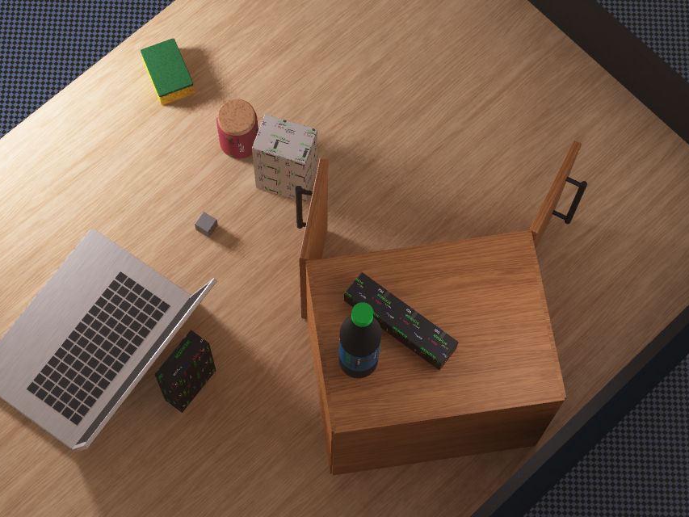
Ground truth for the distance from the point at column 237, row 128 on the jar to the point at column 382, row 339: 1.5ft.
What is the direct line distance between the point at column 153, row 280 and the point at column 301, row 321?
~0.7ft
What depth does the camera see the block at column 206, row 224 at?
~7ft
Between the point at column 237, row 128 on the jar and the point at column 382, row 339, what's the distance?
1.5ft
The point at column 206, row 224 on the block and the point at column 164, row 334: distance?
~0.7ft
